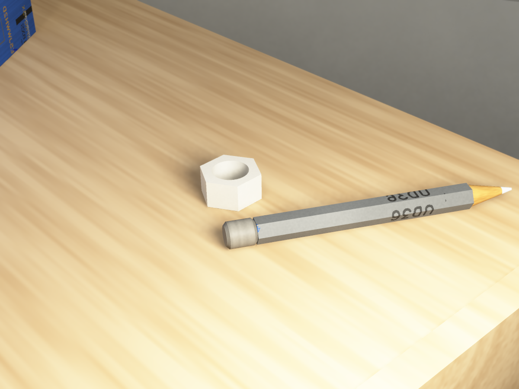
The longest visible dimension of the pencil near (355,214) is 10.1cm.
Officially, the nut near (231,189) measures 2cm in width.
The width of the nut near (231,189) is 2cm.
